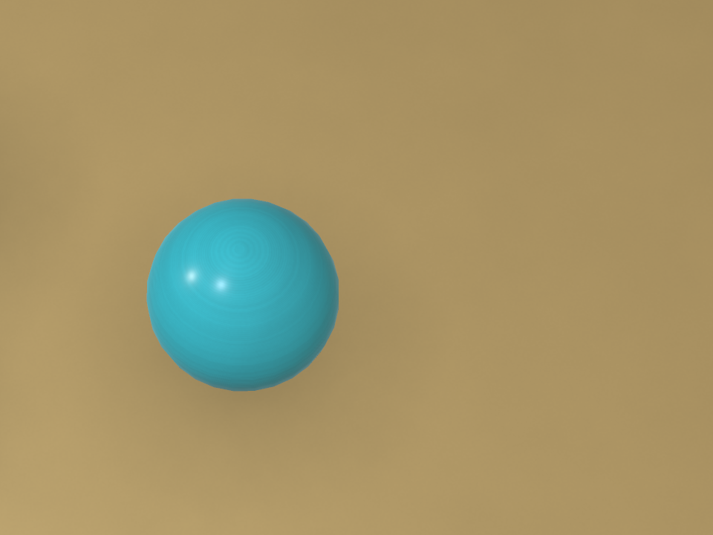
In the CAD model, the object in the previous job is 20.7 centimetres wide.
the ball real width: 5.5 centimetres
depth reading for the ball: 61.9 centimetres
